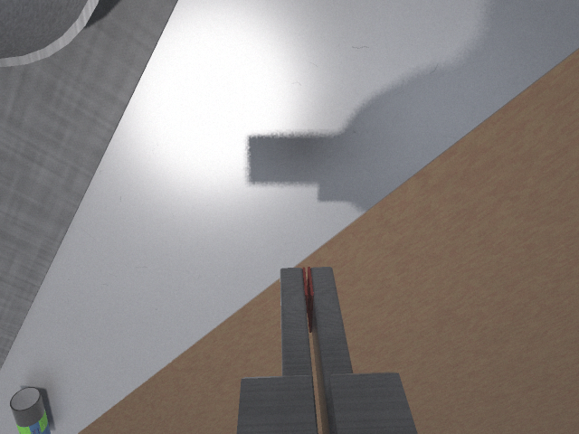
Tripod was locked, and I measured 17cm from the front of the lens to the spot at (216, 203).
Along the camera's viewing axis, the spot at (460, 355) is 132cm out.
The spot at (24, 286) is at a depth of 20cm.
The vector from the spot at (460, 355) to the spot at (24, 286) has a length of 146cm.
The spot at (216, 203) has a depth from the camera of 17cm.
